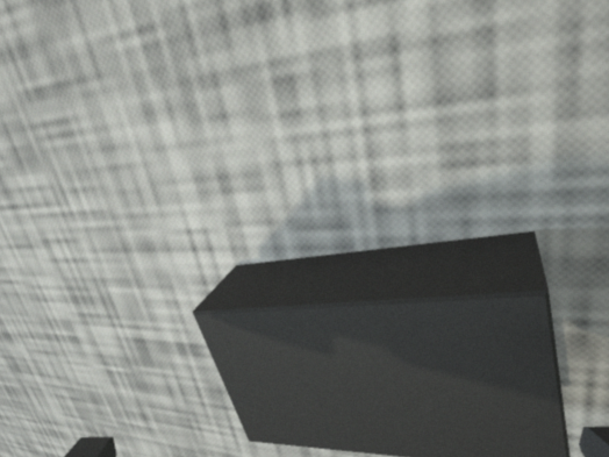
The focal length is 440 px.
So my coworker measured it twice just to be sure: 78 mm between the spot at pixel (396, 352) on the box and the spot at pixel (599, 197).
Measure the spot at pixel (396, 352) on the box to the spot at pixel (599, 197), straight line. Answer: The stated value is 78 mm.
